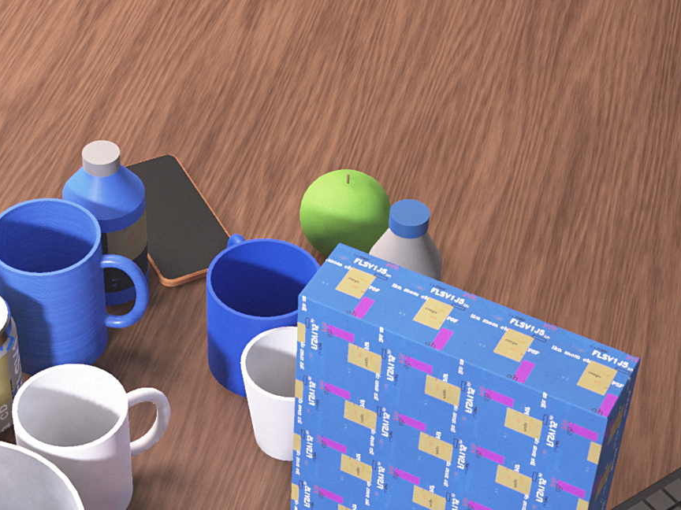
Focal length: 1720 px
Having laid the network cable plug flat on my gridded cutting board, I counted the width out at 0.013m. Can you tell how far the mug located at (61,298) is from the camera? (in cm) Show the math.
True size ≈ 9.8 cm
Endpoints: (7, 301), (127, 258)
Apparent size = √((127 - 7)² + (301 - 258)²) = 127 px
Distance from the camera = focal length · true size / apparent size = 1720 · 9.8 / 127 = 132.7 cm
